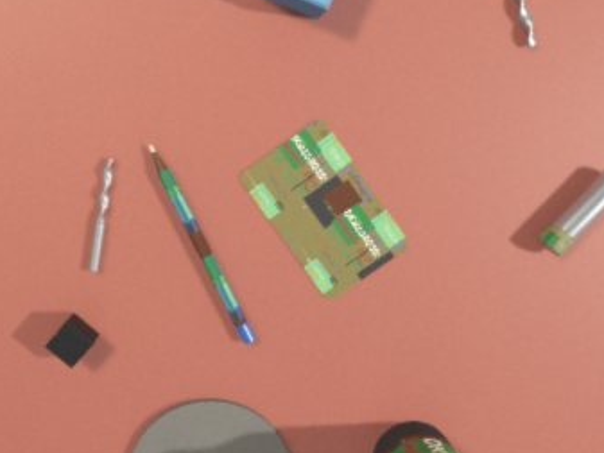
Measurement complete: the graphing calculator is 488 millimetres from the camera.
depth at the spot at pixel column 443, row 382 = 360 millimetres
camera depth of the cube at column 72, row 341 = 310 millimetres
